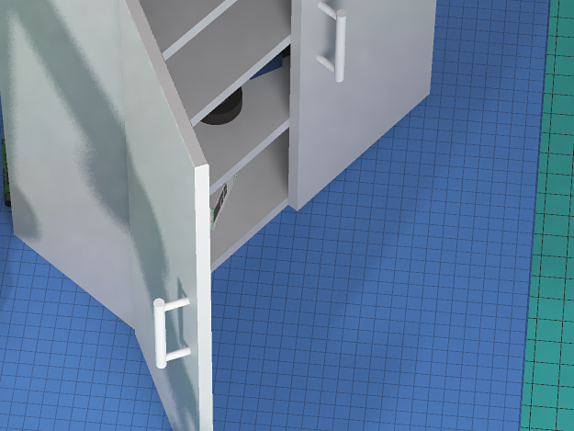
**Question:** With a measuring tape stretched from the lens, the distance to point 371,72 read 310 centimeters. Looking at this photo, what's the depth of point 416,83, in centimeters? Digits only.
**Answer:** 319

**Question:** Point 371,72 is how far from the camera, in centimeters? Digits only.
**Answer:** 310

